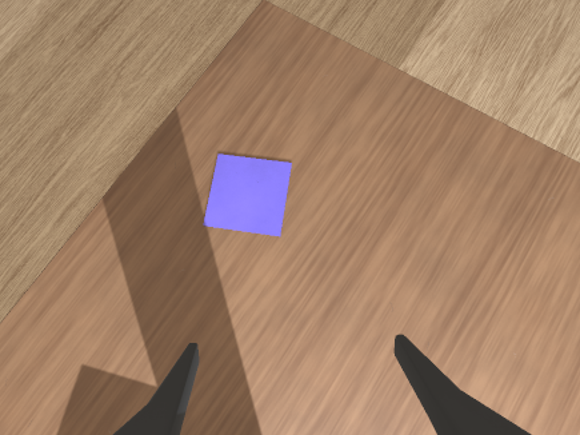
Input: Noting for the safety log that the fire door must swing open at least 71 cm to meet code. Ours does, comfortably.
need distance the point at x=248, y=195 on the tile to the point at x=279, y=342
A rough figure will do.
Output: ~15 cm
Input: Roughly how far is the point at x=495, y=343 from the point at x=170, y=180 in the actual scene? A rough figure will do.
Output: ~35 cm
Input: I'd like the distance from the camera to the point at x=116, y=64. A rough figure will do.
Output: ~137 cm
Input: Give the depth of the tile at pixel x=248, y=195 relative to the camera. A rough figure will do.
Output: ~38 cm
